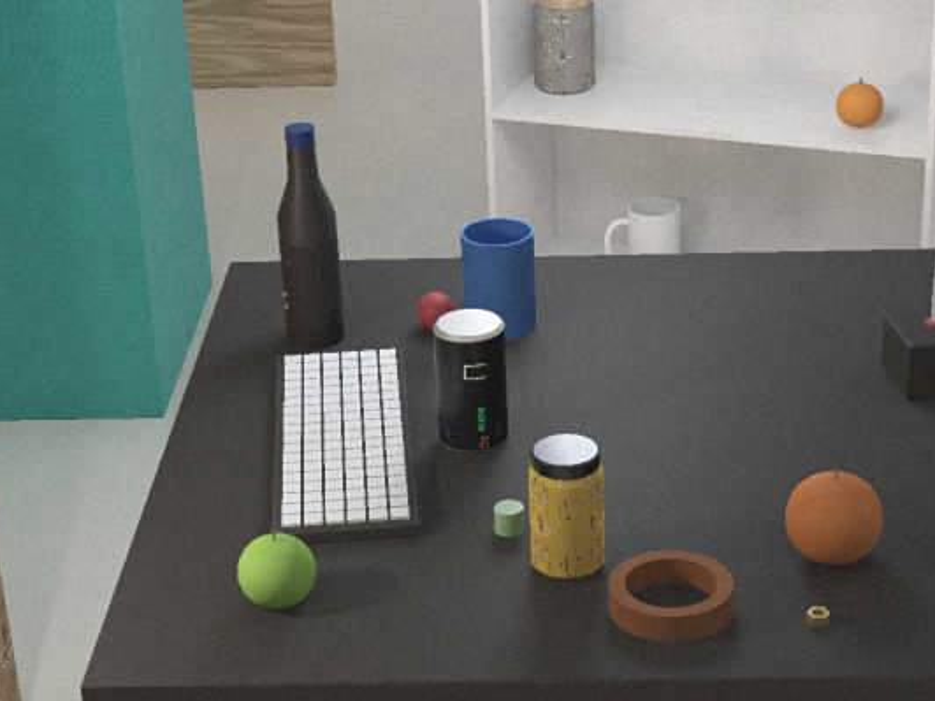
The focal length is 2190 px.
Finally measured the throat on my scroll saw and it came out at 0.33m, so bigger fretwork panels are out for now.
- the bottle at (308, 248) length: 0.24m
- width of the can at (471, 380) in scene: 0.06m
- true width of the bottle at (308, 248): 0.06m
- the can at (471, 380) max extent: 0.13m
